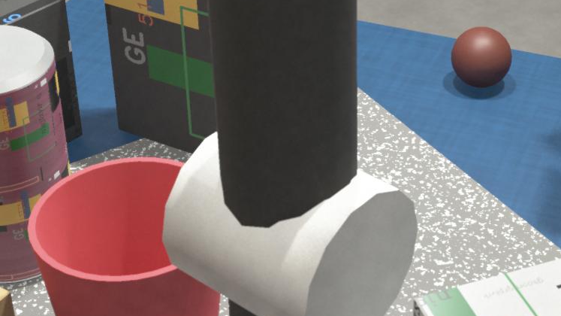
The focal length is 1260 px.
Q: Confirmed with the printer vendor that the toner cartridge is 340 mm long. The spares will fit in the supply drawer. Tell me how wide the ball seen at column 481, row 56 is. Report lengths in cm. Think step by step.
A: Distance from the camera ≈ 81.2 cm
Edge pixels: (459, 35), (503, 78)
Span in pixels = √((503 - 459)² + (78 - 35)²) = 62 px
True span = distance from the camera · span in pixels / focal length = 81.2 · 62 / 1260 = 4.0 cm
